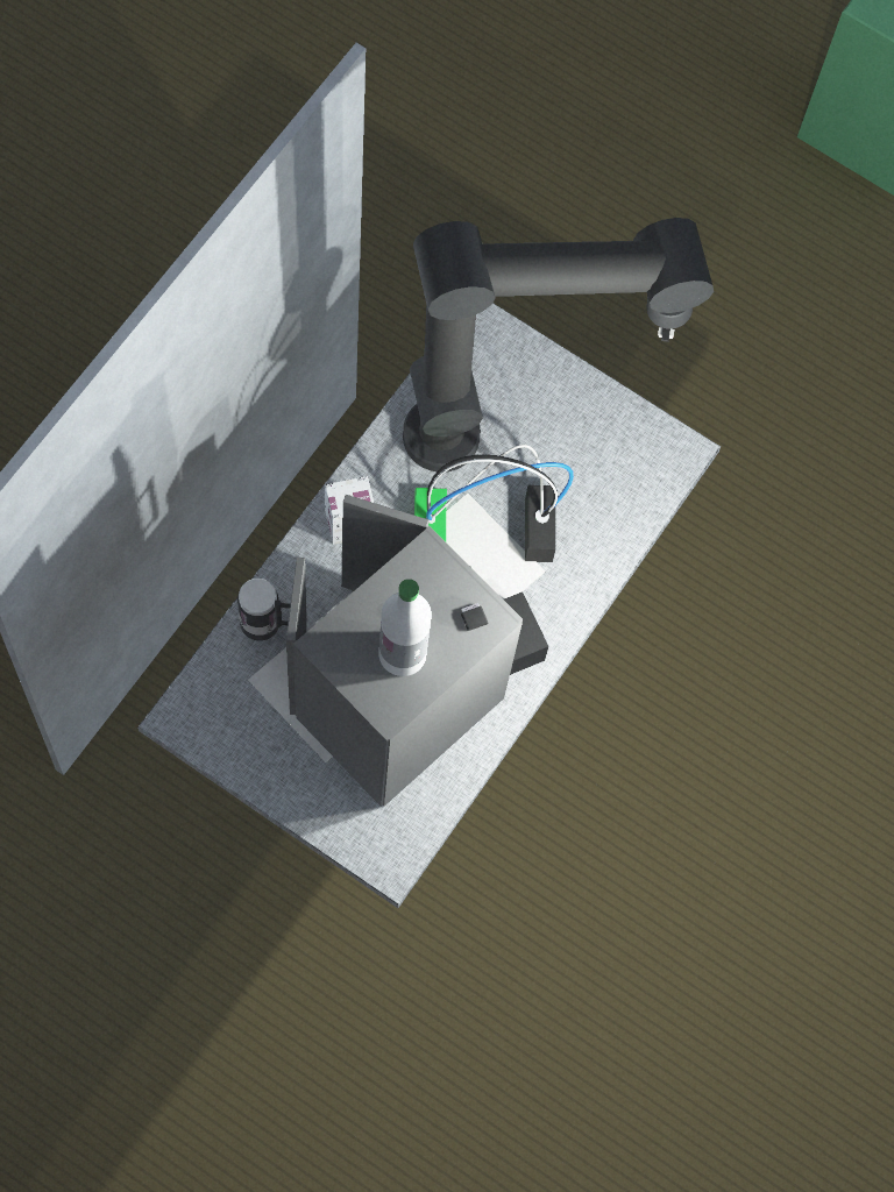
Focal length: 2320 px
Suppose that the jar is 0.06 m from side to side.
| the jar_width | 0.06 m |
